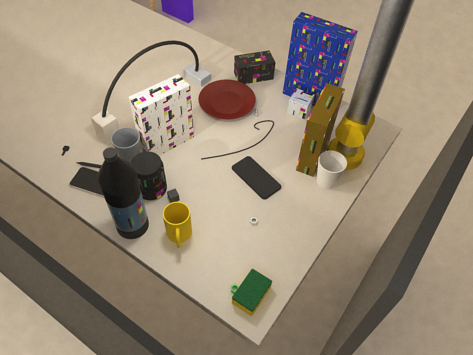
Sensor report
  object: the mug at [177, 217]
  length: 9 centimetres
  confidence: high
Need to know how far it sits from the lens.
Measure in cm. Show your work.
Real span ≈ 9.0 cm (your figure)
Opposite edges: (174, 202), (182, 242)
Span in pixels = √((182 − 174)² + (242 − 202)²) = 41 px
Focal length ≈ 440 px
Depth = focal length × real span / span in pixels = 440 × 9.0 / 41 = 96.6 cm
